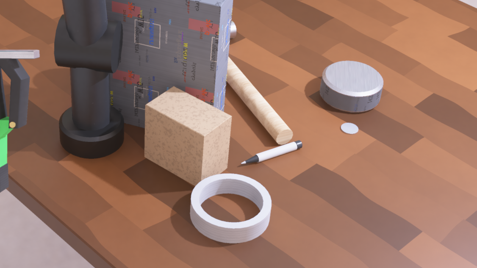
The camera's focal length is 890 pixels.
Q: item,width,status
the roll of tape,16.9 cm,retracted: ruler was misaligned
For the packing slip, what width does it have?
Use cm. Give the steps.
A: Depth ≈ 104.0 cm
Edge pixels: (190, 204), (270, 212)
Apparent size = √((270 − 190)² + (212 − 204)²) = 80 px
True size = depth × apparent size ÷ focal length = 104.0 × 80 ÷ 890 = 9.3 cm
